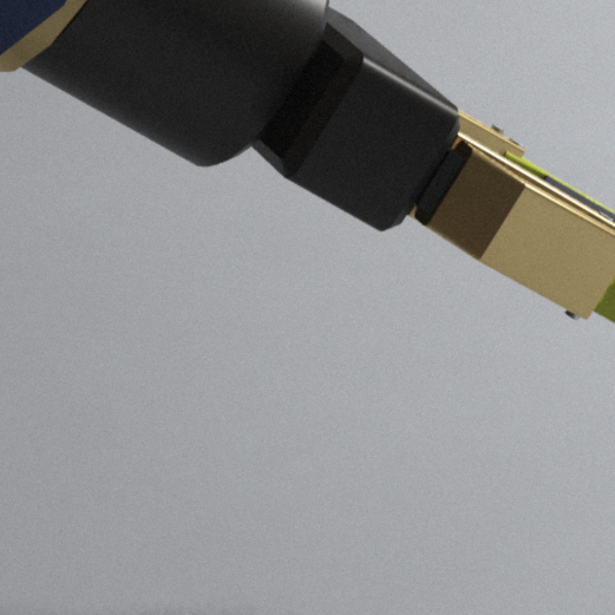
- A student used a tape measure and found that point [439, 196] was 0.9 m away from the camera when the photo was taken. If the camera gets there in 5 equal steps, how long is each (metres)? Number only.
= 0.18
